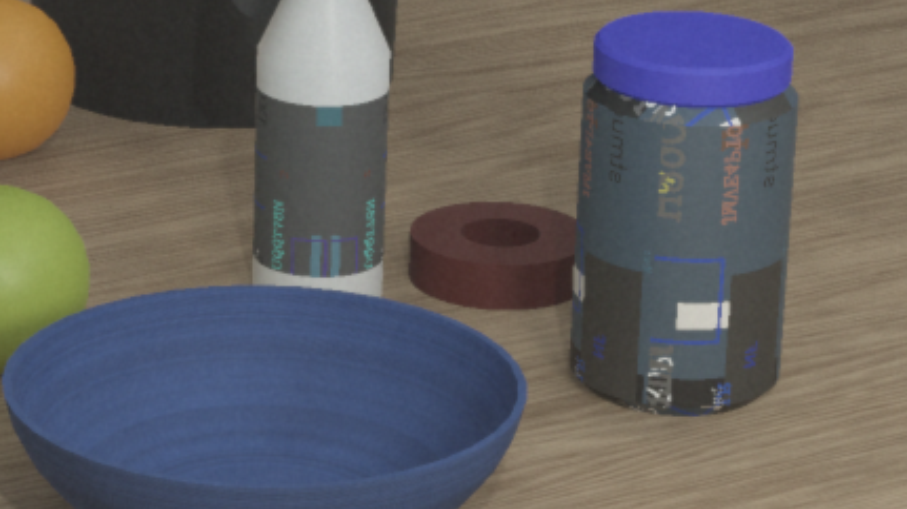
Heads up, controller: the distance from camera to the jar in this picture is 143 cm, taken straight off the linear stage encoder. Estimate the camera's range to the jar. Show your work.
Depth = 143.0 cm (given)
Answer: 143.0 cm
